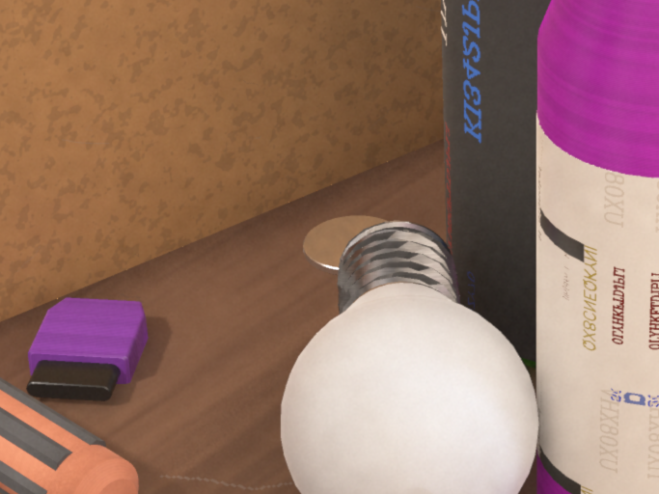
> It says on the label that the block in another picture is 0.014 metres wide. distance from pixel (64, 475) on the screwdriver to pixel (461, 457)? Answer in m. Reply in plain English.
The 3D distance between pixel (64, 475) on the screwdriver and pixel (461, 457) comes to 0.082 metres.
